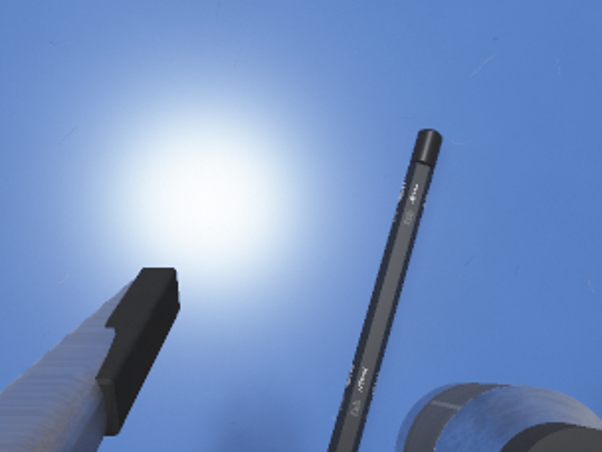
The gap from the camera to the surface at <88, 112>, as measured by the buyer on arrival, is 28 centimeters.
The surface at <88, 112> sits 28 centimeters from the camera.
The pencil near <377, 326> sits 25.5 centimeters from the camera.
